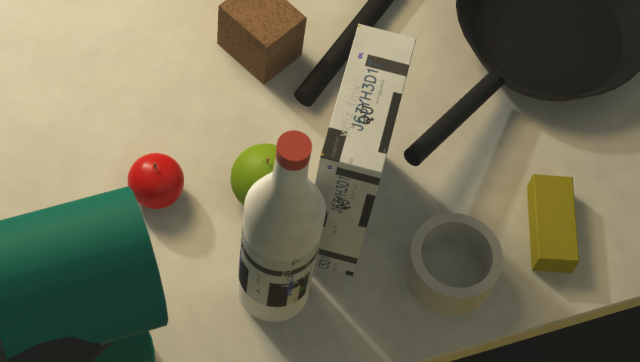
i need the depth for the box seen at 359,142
1141 millimetres
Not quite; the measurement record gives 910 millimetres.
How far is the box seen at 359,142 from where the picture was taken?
910 millimetres
